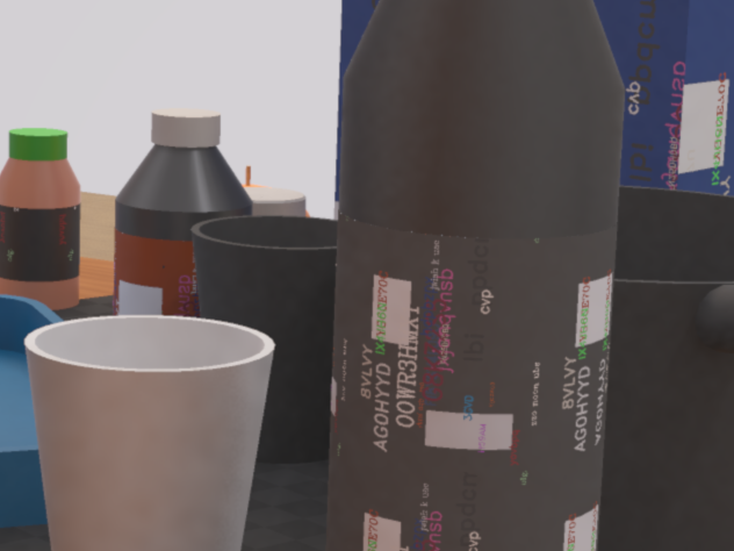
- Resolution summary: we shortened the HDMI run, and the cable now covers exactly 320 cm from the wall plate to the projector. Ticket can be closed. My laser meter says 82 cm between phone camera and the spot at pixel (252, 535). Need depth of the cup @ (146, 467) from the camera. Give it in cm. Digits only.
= 69
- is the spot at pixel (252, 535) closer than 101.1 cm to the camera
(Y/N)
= Y.
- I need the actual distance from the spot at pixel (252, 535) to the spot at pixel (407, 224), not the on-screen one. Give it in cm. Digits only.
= 26.1
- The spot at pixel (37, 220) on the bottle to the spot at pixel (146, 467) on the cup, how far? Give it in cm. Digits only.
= 49.3
